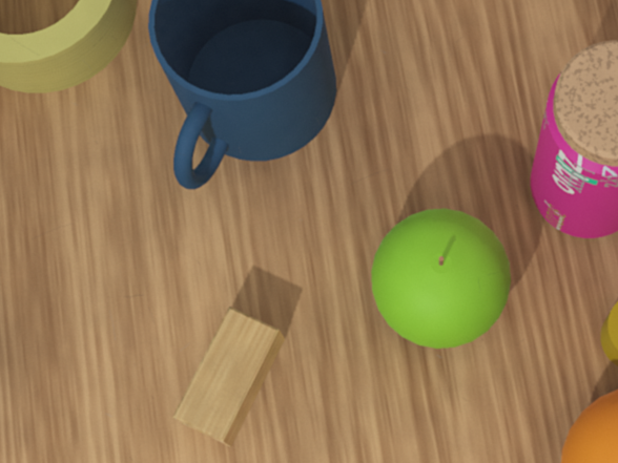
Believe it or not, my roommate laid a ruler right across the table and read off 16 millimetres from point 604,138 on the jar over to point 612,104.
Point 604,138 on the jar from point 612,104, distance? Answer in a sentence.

Measured point to point, point 604,138 on the jar and point 612,104 are 16 millimetres apart.

